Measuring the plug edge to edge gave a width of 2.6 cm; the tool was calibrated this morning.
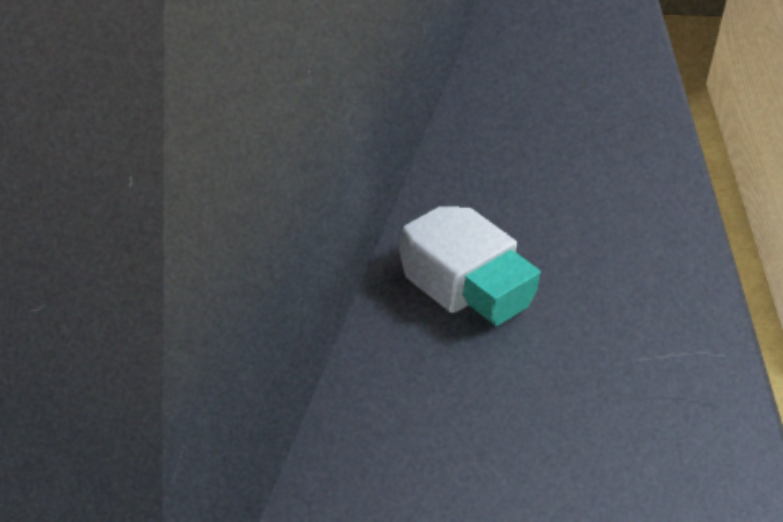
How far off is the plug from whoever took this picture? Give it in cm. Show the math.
Actual size = 2.6 cm (your figure)
Edges: (439, 301), (494, 228)
Size in the image = sqrt((494 - 439)^2 + (301 - 228)^2) = 91 px
Focal length ≈ 1730 px
Distance from the camera = focal length * actual size / size in the image = 1730 * 2.6 / 91 = 49.4 cm
